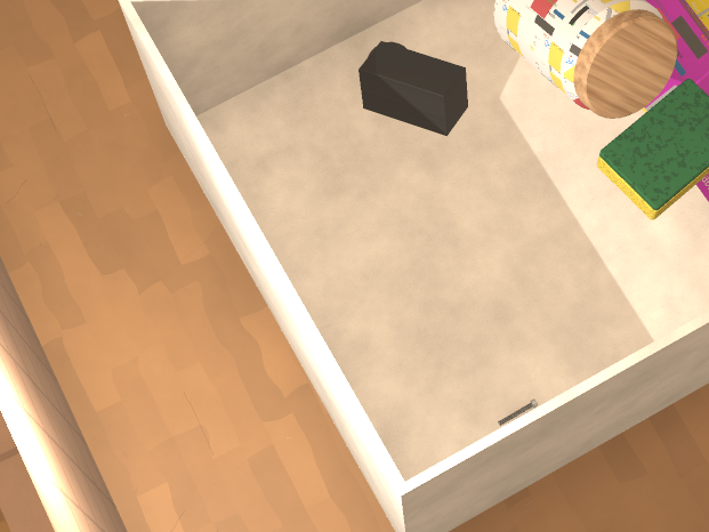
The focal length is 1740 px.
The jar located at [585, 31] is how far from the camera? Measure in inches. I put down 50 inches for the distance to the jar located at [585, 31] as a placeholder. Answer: 46 inches
